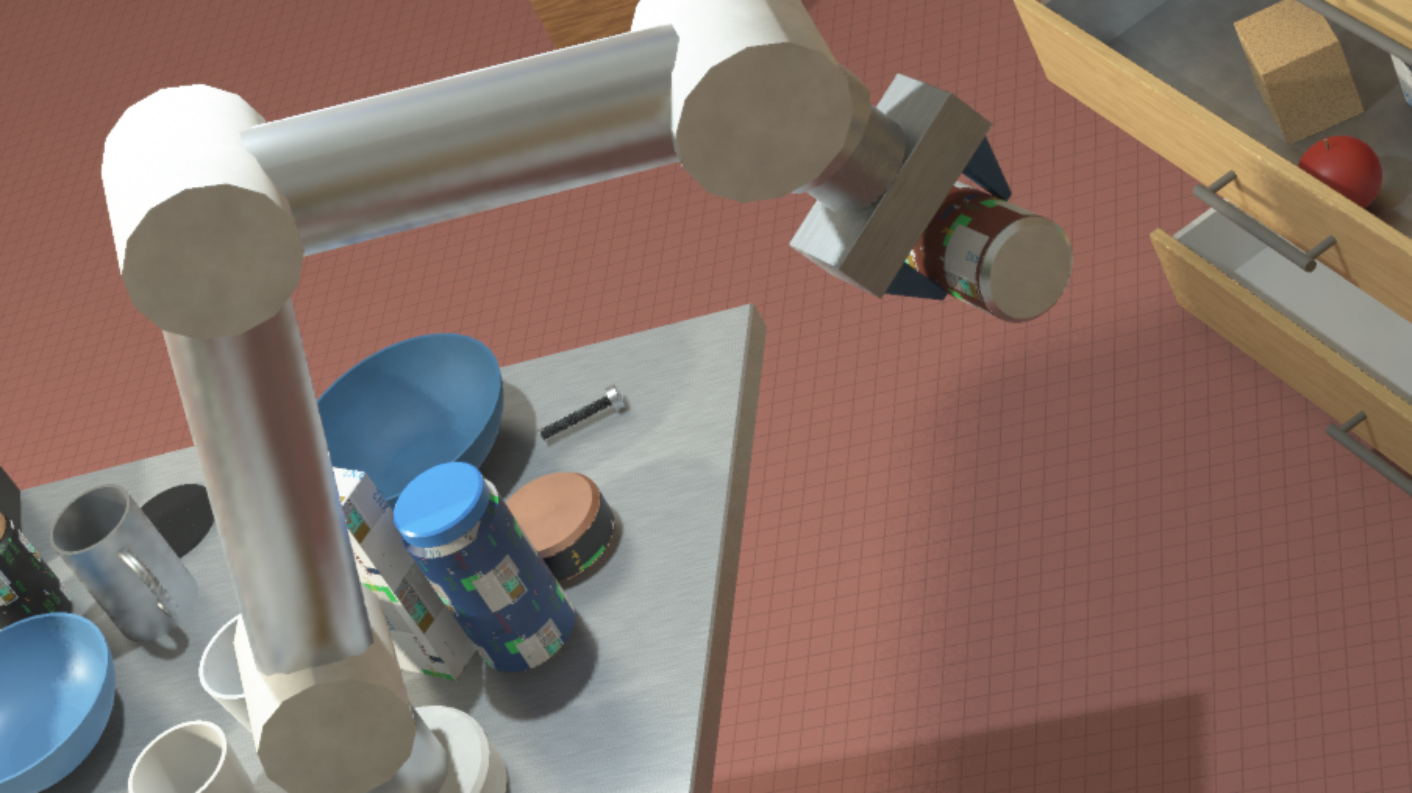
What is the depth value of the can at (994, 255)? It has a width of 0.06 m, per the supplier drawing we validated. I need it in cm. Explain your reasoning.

Physical size ≈ 6.0 cm (as stated)
Edges: (970, 303), (1019, 207)
Apparent size = √((1019 - 970)² + (303 - 207)²) = 108 px
Focal length ≈ 3030 px
Depth = focal length · physical size / apparent size = 3030 · 6.0 / 108 = 168.3 cm
